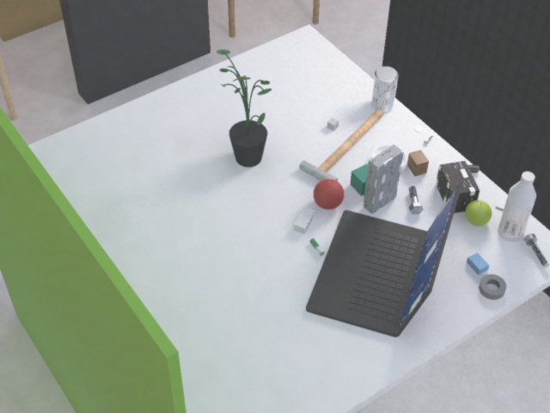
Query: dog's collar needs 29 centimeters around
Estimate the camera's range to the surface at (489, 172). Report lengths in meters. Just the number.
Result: 3
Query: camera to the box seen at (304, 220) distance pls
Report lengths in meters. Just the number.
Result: 2.29
